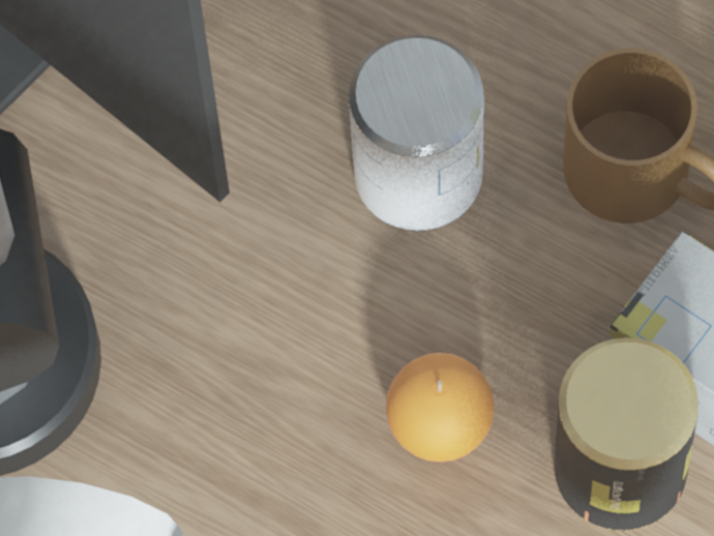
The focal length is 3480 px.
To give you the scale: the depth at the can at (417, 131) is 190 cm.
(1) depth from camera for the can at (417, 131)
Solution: 190 cm
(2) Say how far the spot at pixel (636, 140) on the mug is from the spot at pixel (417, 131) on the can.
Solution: 17 cm
